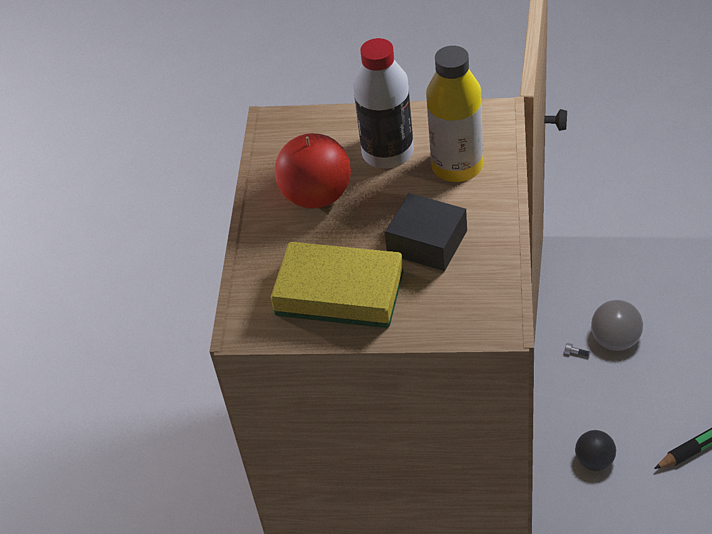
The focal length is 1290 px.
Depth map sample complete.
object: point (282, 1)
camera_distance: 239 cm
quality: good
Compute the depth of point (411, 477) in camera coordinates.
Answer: about 132.3 cm
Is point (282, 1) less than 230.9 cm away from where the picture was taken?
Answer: nope
